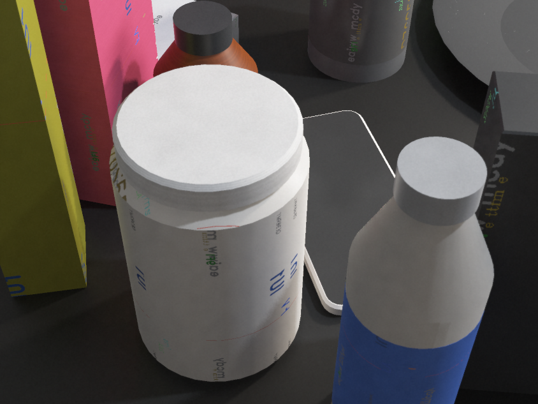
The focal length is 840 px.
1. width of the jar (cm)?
Around 8 centimeters.
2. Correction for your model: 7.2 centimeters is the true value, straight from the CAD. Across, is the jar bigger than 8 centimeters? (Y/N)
N.
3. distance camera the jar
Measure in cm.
Around 29.2 centimeters.
